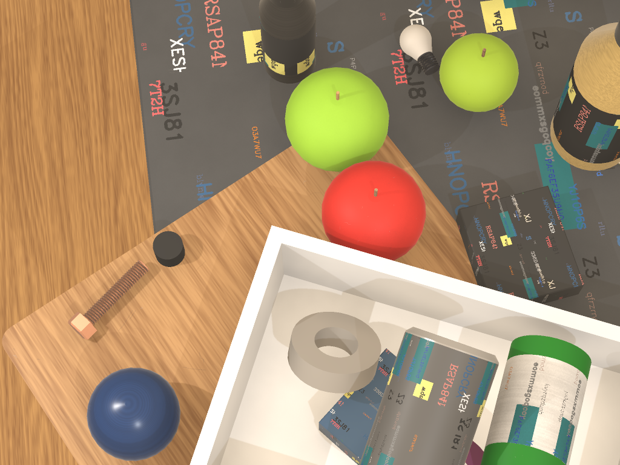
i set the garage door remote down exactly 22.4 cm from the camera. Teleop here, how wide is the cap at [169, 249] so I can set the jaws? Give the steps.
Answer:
Depth ≈ 102.3 cm
Opposite edges: (154, 253), (182, 245)
Apparent span = √((182 − 154)² + (253 − 245)²) = 29 px
Focal length ≈ 1340 px
Actual span = depth × apparent span ÷ focal length = 102.3 × 29 ÷ 1340 = 2.2 cm
